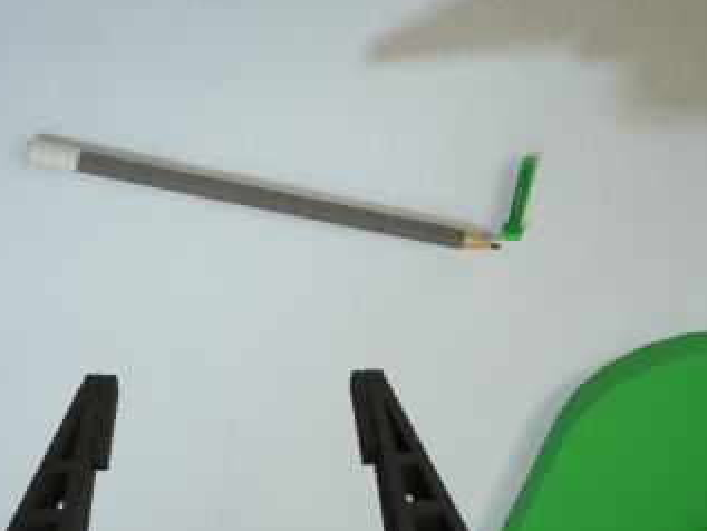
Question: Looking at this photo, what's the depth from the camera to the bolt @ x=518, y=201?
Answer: 24.2 cm

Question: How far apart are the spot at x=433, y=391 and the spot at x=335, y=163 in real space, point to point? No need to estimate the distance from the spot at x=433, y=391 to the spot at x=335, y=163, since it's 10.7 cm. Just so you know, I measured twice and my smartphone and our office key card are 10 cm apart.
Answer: 10.7 cm

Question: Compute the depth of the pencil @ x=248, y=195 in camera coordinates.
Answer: 22.4 cm

